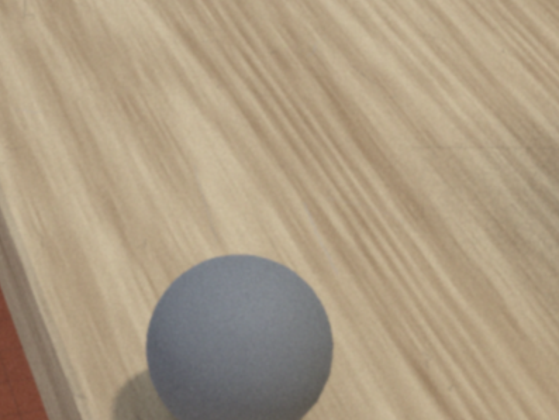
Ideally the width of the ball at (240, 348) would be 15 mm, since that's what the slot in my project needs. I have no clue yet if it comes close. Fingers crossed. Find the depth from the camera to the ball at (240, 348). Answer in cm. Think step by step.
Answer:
Actual size ≈ 4.1 cm
Edge pixels: (173, 281), (304, 413)
Size in the image = √((304 - 173)² + (413 - 281)²) = 186 px
Focal length ≈ 1690 px
Depth = focal length · actual size / size in the image = 1690 · 4.1 / 186 = 37.3 cm
